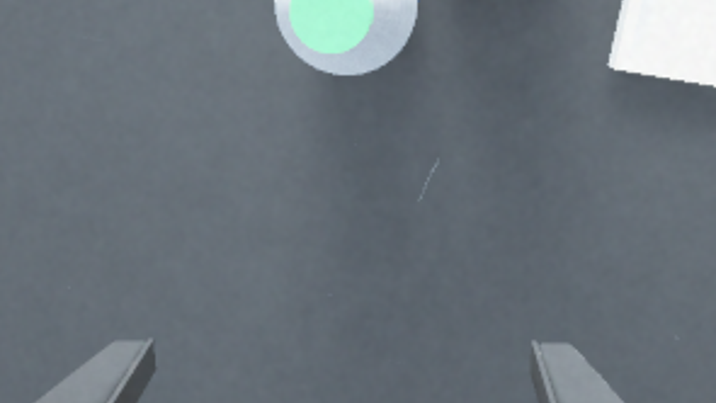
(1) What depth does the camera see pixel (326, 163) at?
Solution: 43.3 cm
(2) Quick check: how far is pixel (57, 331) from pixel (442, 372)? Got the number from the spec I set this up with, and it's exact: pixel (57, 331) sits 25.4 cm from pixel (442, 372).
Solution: 25.4 cm
